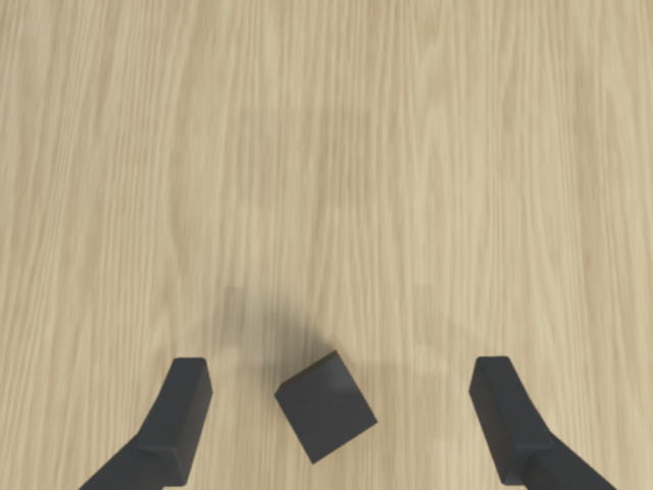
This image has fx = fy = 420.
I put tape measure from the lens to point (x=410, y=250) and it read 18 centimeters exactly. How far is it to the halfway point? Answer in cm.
9 centimeters
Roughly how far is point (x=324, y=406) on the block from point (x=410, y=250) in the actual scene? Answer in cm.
7.4 centimeters
